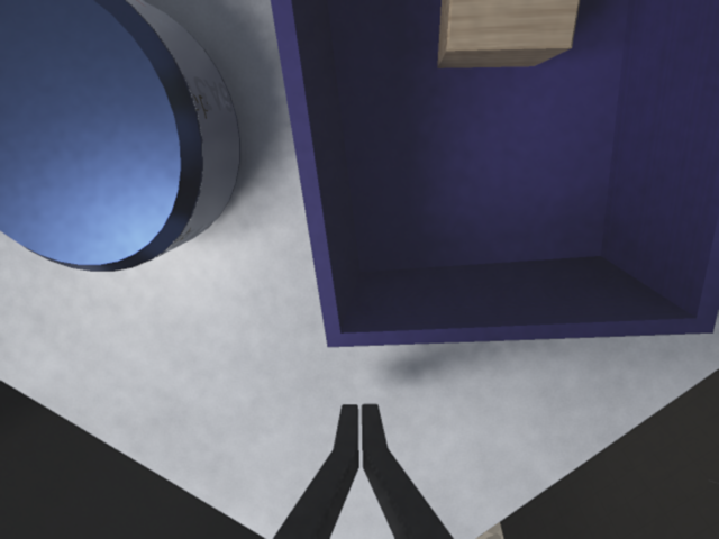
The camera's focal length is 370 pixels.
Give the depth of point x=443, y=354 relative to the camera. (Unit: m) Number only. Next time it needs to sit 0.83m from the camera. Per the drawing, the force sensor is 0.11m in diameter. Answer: 0.155
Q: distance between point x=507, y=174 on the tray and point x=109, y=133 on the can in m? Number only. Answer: 0.12
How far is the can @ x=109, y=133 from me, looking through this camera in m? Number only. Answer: 0.103
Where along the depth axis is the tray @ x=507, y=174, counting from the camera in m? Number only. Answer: 0.125
